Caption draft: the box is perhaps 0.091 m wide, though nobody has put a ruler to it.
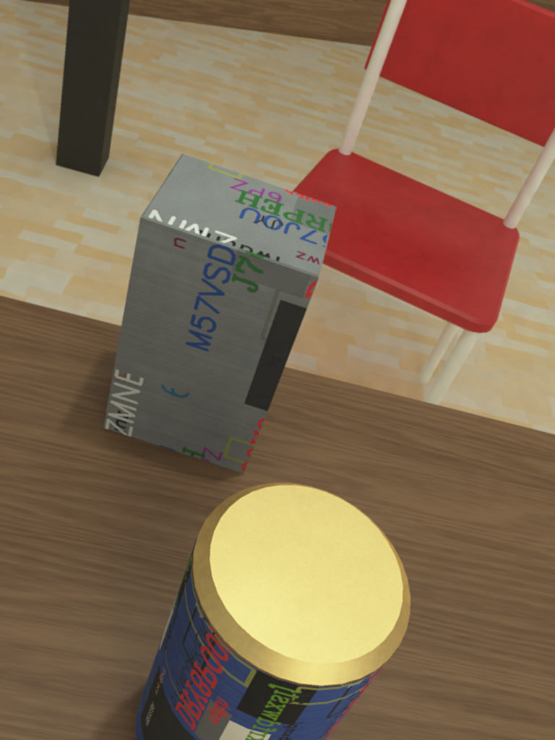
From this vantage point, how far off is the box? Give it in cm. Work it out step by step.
Real size ≈ 7.6 cm
Opposite edges: (129, 286), (294, 341)
Size in pixels = √((294 - 129)² + (341 - 286)²) = 174 px
Focal length ≈ 750 px
Distance = focal length · real size / size in pixels = 750 · 7.6 / 174 = 32.8 cm
